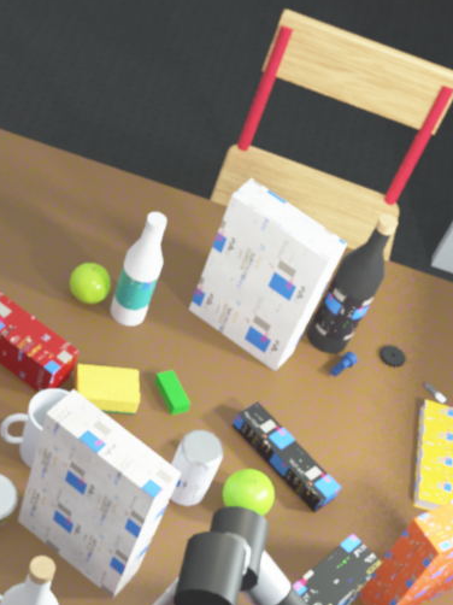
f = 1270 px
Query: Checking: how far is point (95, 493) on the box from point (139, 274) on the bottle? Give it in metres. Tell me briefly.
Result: Close to 0.49 m.
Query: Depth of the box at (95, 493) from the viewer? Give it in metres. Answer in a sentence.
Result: It's 1.7 m away.
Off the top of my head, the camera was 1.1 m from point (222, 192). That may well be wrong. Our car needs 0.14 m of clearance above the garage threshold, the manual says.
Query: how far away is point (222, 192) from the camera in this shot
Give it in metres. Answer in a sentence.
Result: The camera is 3.01 m from point (222, 192).
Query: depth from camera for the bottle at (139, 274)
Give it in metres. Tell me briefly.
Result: 2.08 m.
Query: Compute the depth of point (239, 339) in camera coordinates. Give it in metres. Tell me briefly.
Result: 2.2 m from the camera.
